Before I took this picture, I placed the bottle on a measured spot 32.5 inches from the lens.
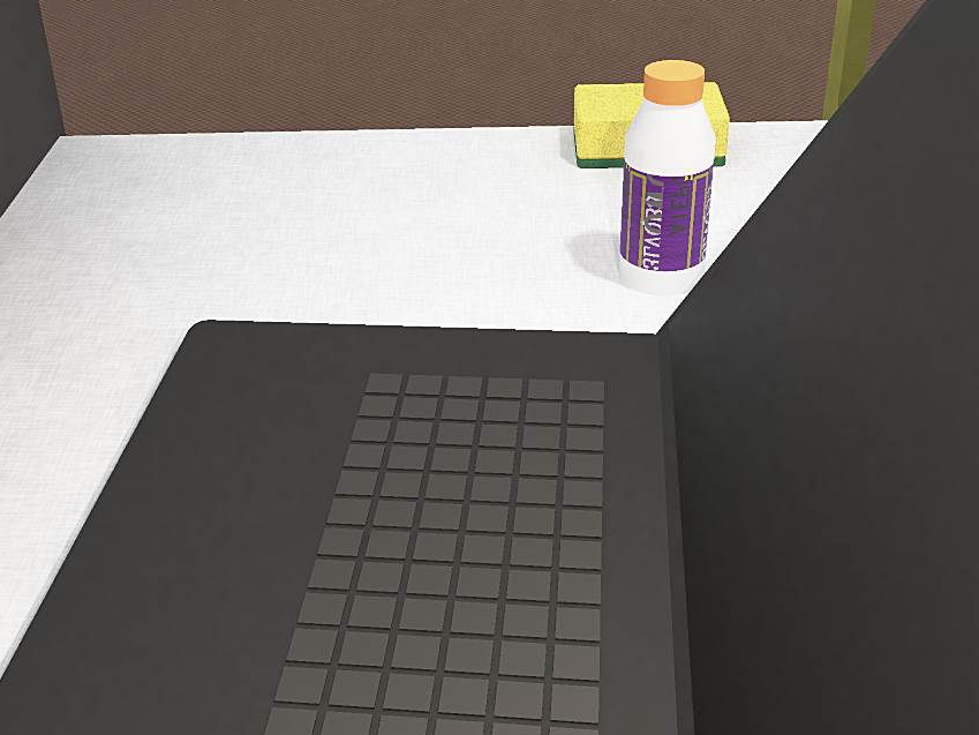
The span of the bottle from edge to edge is 2.2 inches.
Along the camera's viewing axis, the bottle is 32.5 inches out.
